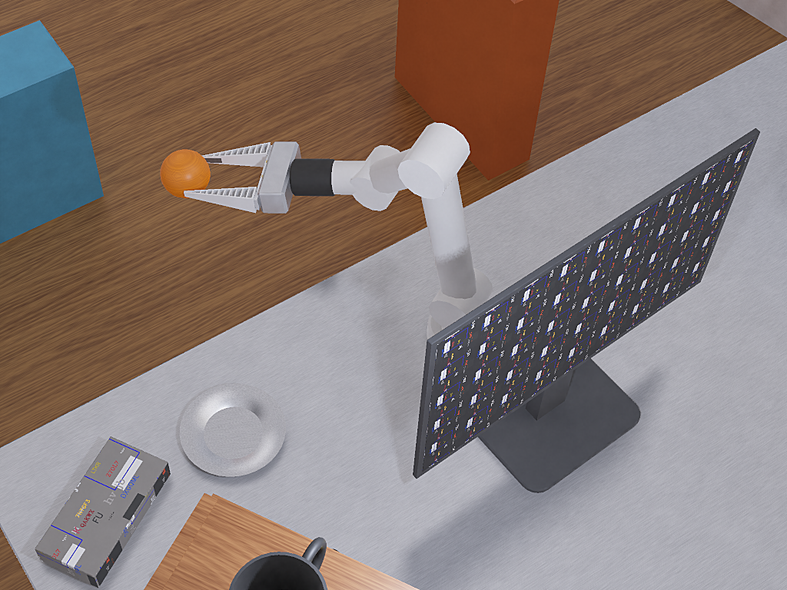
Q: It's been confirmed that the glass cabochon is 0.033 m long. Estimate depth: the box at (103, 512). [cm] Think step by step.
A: True size ≈ 19.2 cm
Endpoints: (64, 571), (141, 450)
Apparent size = √((141 - 64)² + (571 - 450)²) = 143 px
Focal length ≈ 1310 px
Depth = focal length × true size / apparent size = 1310 × 19.2 / 143 = 175.9 cm
